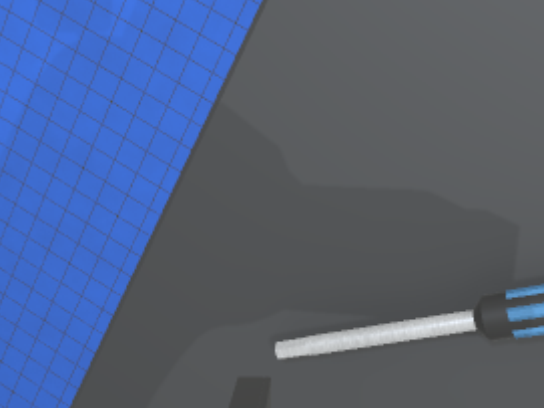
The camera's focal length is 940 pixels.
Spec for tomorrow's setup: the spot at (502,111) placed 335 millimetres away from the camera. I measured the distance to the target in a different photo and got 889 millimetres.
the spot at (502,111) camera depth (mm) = 241
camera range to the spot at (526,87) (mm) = 237
